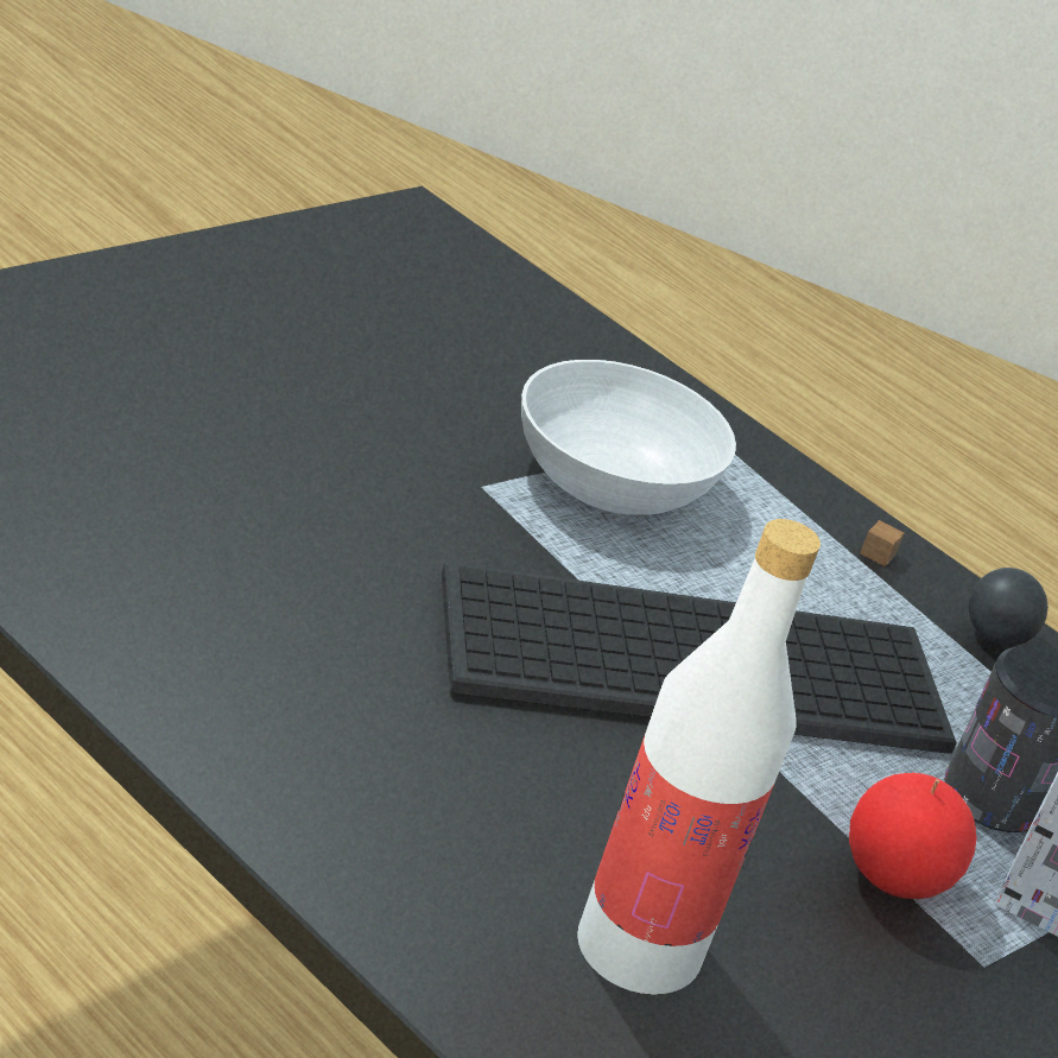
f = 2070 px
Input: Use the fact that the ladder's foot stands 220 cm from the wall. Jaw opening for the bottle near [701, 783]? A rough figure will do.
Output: Roughly 7 cm
